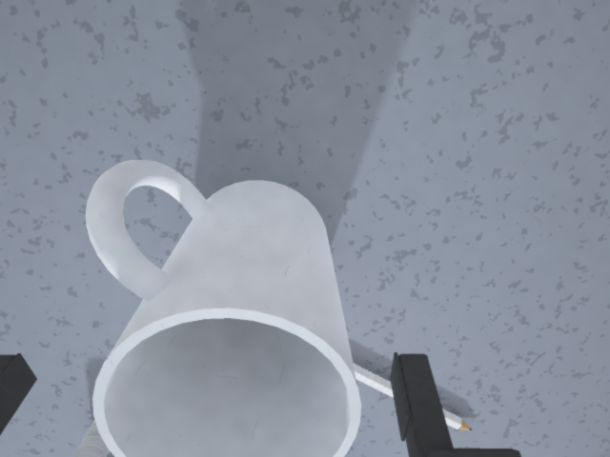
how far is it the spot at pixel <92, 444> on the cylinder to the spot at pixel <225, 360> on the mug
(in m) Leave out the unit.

0.134

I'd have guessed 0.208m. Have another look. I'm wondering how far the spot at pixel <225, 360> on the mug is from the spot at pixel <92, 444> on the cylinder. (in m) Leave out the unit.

0.134

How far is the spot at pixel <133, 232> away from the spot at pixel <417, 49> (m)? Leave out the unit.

0.169

